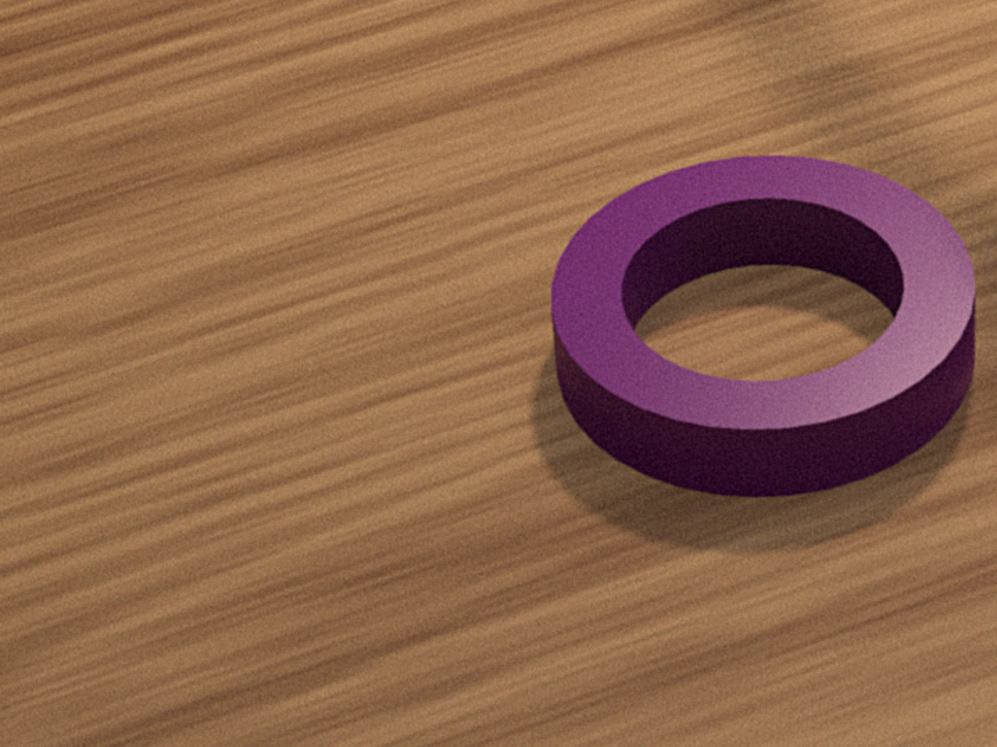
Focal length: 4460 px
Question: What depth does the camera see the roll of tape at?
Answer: Close to 45.4 in.

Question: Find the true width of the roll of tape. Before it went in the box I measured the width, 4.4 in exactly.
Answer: 4.4 in, going by the figure you gave.

